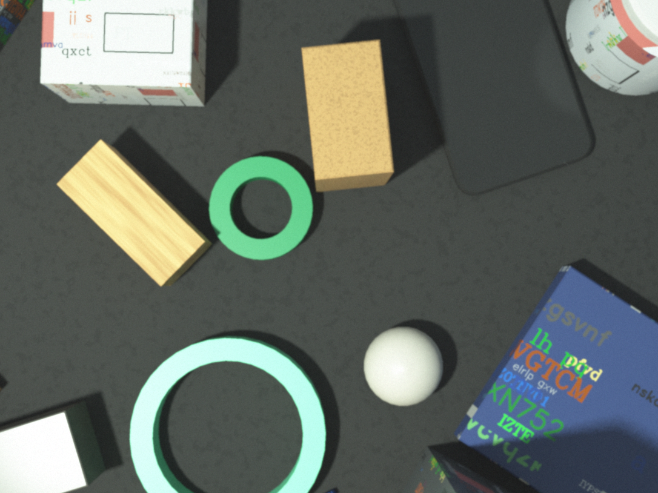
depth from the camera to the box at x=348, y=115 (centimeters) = 58
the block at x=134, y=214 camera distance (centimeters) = 63
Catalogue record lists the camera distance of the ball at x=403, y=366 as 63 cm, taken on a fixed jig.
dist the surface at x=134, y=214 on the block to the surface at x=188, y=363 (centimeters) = 8
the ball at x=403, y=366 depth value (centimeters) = 63
